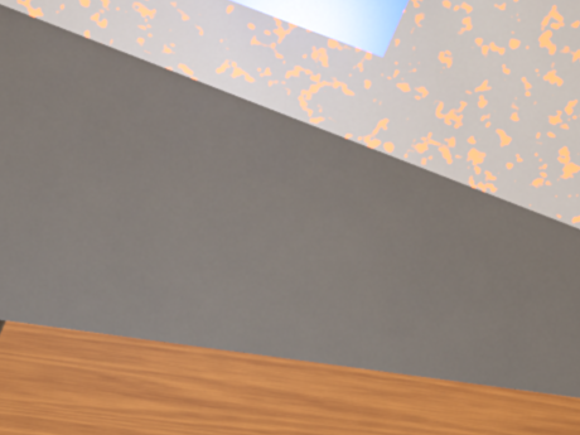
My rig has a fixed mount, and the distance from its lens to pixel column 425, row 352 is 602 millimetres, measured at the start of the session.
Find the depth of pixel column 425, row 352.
602 millimetres
